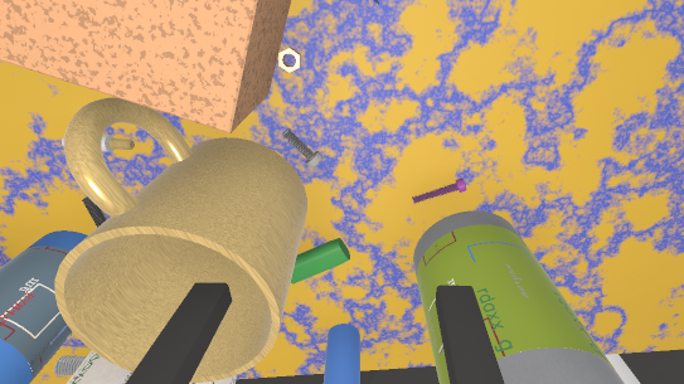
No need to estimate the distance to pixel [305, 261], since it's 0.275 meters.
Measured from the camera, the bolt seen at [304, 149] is 0.234 meters away.
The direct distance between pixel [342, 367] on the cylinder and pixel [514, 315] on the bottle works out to 0.162 meters.
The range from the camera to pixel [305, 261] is 0.275 meters.
